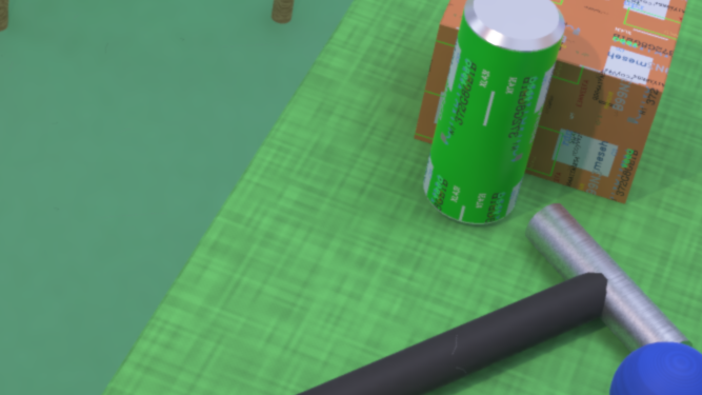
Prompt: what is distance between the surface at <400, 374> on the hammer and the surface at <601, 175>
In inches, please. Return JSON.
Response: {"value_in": 8.1}

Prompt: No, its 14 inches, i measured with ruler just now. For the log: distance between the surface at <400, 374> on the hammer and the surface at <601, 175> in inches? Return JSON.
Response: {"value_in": 14}

